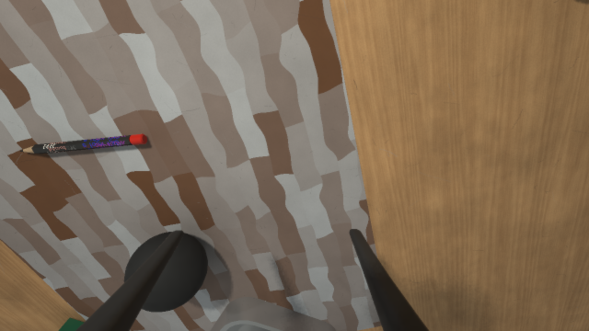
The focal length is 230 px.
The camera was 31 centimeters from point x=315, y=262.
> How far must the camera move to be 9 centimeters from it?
That comes to 22 centimeters.
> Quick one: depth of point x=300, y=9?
Depth: 19.1 centimeters.
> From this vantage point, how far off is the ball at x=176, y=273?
22.5 centimeters.
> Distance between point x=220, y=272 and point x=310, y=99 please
I get 25.7 centimeters.
